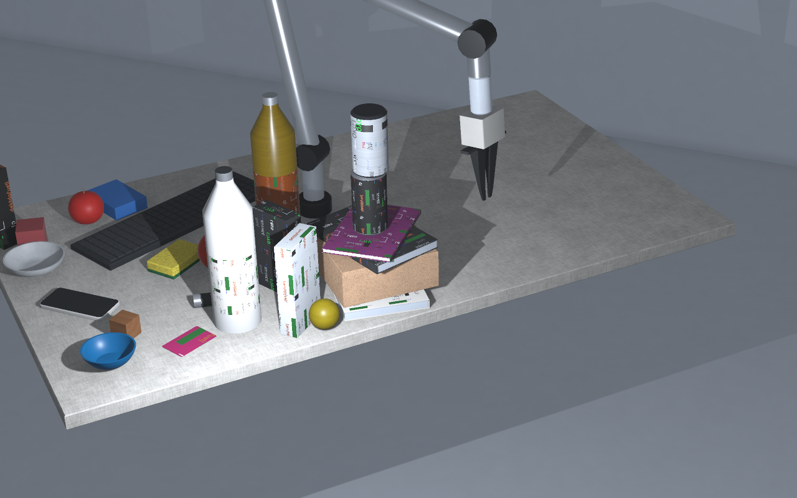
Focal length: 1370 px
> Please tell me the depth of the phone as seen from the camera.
2.57 m.
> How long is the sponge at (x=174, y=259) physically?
0.11 m.
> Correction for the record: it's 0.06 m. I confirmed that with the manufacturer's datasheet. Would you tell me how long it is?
0.06 m.
